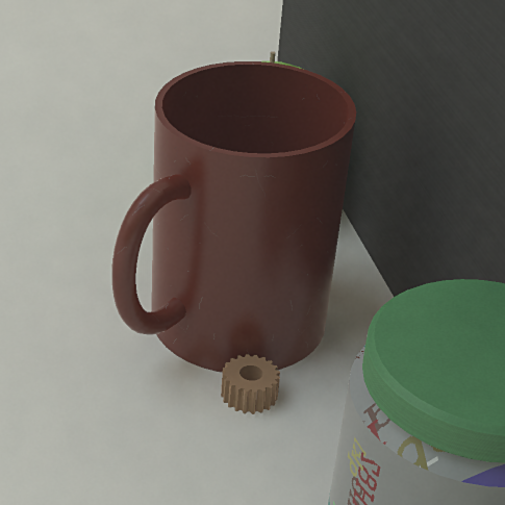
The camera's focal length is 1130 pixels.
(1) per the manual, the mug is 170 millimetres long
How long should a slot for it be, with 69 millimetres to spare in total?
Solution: That would be 239 millimetres.
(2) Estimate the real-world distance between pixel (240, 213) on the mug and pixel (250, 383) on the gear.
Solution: Straight line: 94 millimetres.
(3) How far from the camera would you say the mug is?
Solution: Depth: 564 millimetres.
